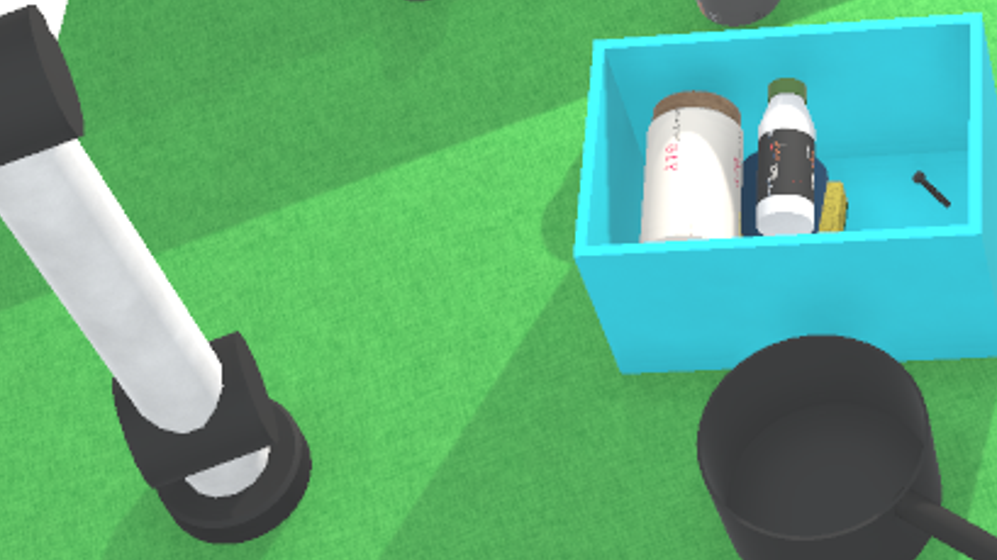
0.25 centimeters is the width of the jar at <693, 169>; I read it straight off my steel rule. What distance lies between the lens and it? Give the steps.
0.25 centimeters can't be right, so I'll go by the picture.
Physical span: about 7.3 cm
Endpoints: (646, 165), (741, 170)
Span in pixels = sqrt((741 - 646)^2 + (170 - 165)^2) = 95 px
Focal length: about 2960 px
Depth = focal length * physical span / span in pixels = 2960 * 7.3 / 95 = 227.5 cm
